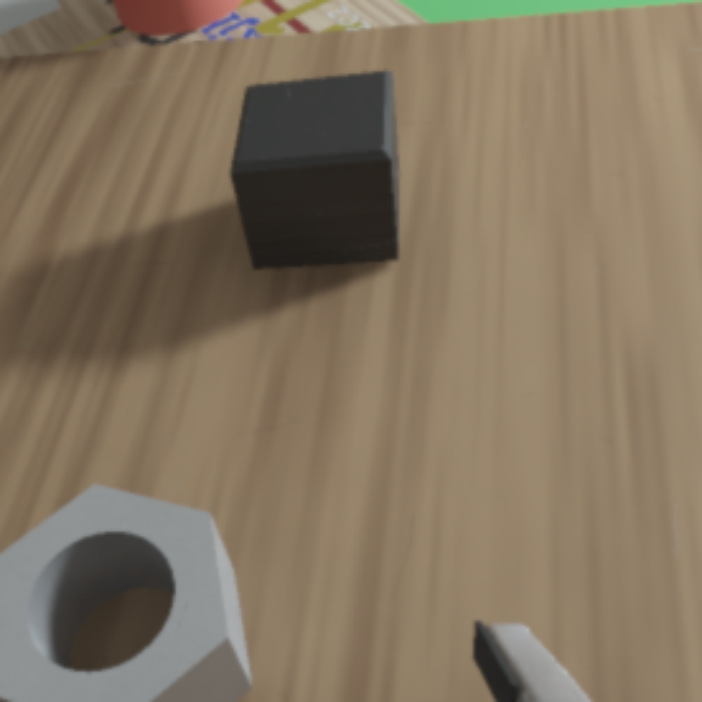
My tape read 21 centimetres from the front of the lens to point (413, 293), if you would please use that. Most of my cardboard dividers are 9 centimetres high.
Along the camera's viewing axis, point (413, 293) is 21 centimetres out.
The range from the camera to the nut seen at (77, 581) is 16 centimetres.
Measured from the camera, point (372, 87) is 21 centimetres away.
